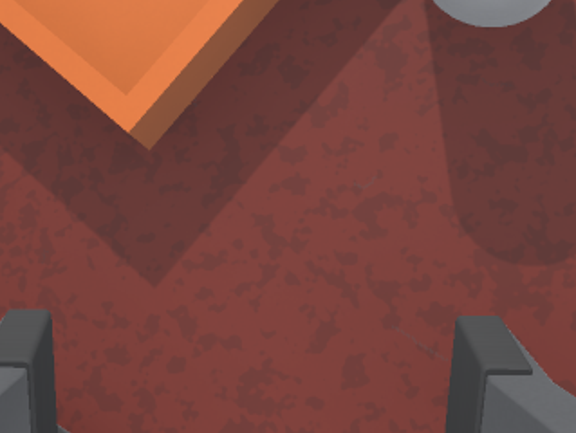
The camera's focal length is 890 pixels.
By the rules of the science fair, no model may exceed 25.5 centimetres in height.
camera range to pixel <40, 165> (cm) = 18.6
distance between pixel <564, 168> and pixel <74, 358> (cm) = 10.4
